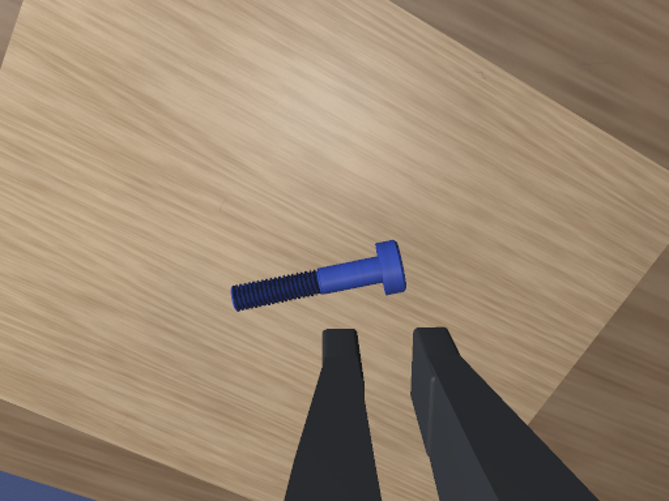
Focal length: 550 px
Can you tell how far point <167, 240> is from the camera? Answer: 242 mm
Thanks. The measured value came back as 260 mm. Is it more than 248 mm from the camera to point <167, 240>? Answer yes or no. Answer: yes
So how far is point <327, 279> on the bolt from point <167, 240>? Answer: 78 mm
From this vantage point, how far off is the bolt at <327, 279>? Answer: 249 mm
